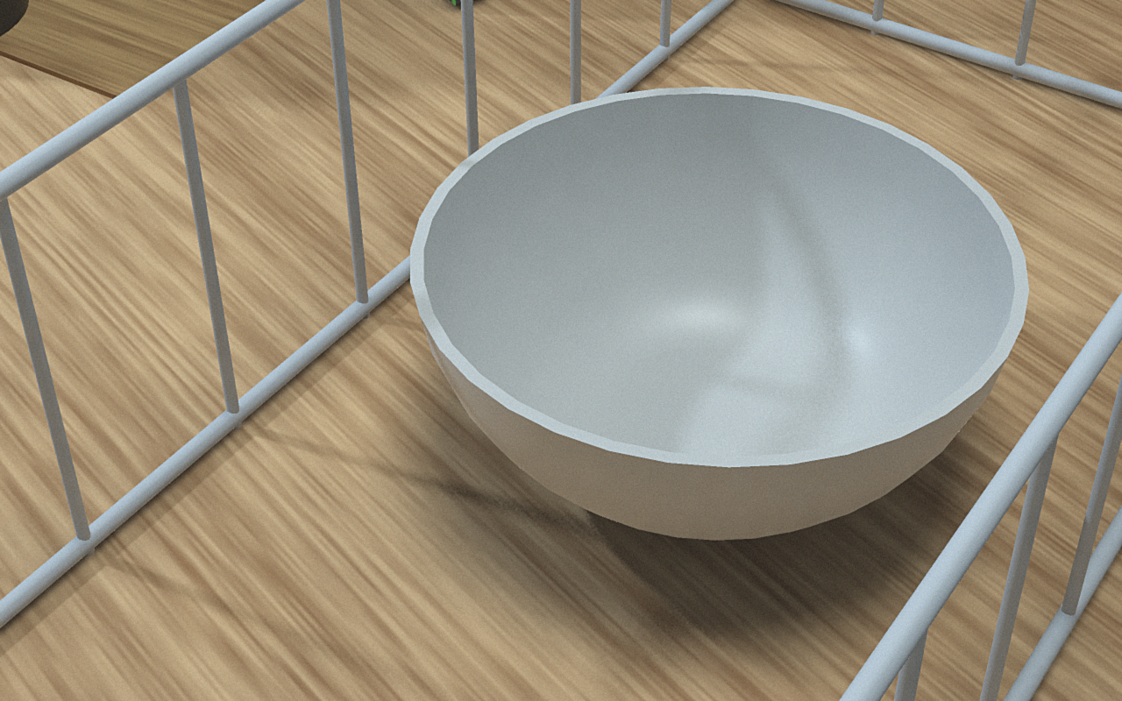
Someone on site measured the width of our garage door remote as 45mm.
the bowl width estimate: 129mm
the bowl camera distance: 465mm
